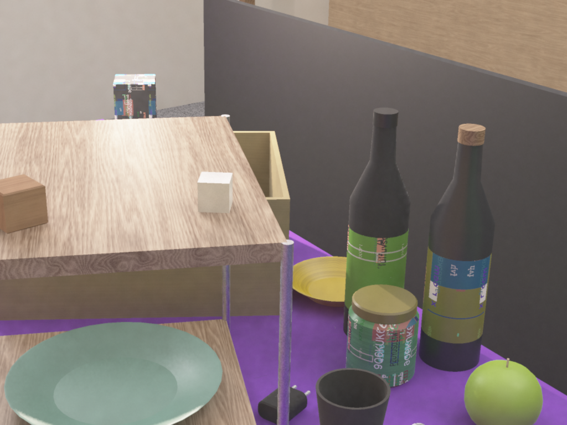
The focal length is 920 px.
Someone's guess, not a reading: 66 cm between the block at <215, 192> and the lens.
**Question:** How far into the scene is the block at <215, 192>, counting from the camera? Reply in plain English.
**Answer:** About 81 cm.

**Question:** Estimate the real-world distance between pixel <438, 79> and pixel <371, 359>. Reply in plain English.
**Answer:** I'd say 64.5 cm.

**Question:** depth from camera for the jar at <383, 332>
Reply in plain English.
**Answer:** The depth is 105.8 cm.

